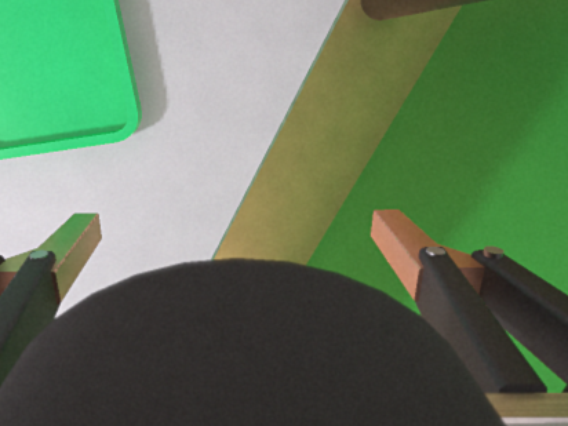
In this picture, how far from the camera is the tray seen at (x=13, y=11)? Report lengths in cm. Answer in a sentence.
The camera sees the tray seen at (x=13, y=11) at a depth of 21.4 centimetres.
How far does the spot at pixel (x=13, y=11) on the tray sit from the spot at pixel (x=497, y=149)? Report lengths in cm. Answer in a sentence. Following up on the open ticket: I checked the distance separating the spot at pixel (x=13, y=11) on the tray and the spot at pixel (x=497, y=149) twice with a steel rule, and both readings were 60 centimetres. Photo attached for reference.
The segment joining the spot at pixel (x=13, y=11) on the tray and the spot at pixel (x=497, y=149) has a length of 60 centimetres.
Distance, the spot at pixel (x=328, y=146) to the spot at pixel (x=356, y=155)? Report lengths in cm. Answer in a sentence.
The straight-line distance between the spot at pixel (x=328, y=146) and the spot at pixel (x=356, y=155) is 6.5 centimetres.
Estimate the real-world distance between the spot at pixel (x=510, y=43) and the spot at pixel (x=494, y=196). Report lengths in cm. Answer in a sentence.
Measured point to point, the spot at pixel (x=510, y=43) and the spot at pixel (x=494, y=196) are 27.4 centimetres apart.
